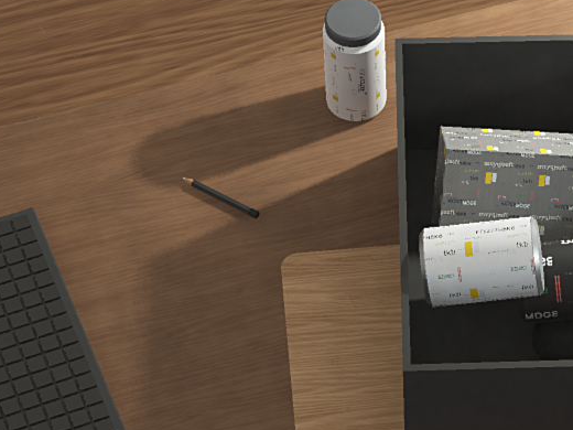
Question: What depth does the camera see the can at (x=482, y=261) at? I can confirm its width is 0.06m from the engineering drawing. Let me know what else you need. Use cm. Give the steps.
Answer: Actual size ≈ 6.0 cm (as stated)
Opposite edges: (477, 222), (485, 300)
Size in the image = √((485 - 477)² + (300 - 222)²) = 78 px
Focal length ≈ 3130 px
Distance from the camera = focal length × actual size / size in the image = 3130 × 6.0 / 78 = 240.8 cm
